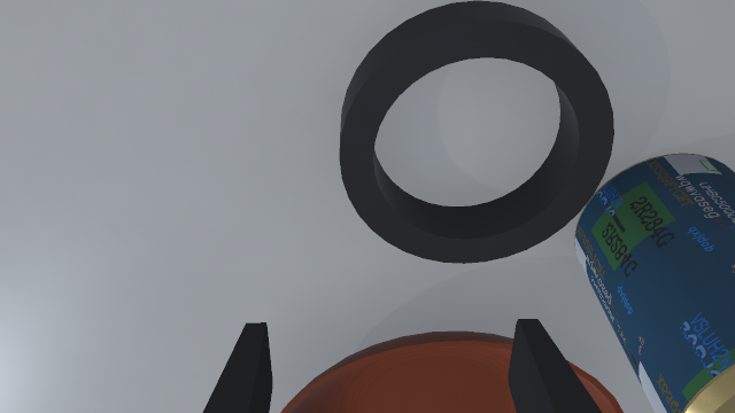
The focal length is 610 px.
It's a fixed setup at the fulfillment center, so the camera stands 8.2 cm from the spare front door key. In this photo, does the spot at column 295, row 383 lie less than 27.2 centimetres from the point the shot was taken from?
Nope.
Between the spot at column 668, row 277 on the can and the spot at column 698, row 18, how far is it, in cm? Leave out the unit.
9.7
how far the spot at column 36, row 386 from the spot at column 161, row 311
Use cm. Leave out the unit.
9.2
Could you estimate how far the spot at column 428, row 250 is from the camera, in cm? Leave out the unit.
24.9
